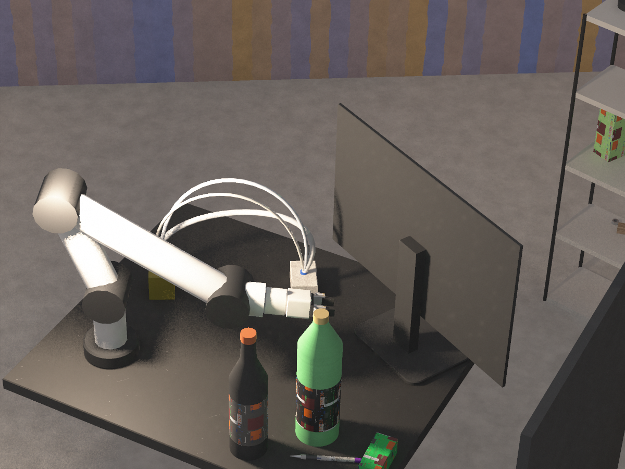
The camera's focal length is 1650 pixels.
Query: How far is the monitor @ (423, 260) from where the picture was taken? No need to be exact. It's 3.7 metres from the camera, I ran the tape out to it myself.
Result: 3.7 metres
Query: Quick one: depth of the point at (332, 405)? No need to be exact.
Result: 3.6 metres
